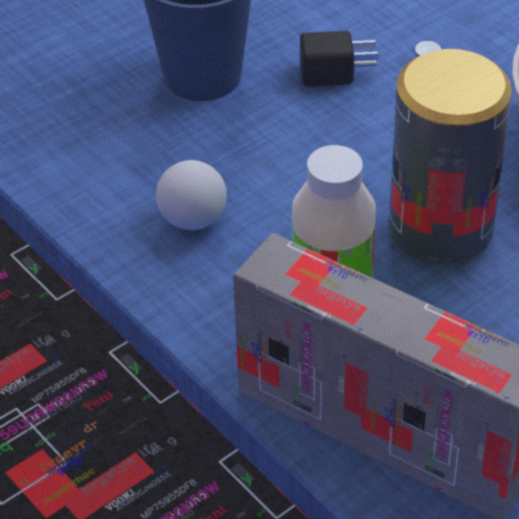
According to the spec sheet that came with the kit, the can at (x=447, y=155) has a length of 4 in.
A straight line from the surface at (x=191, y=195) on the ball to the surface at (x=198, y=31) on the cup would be 4 in long.
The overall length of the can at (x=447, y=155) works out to 4 in.
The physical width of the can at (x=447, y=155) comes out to 2 in.
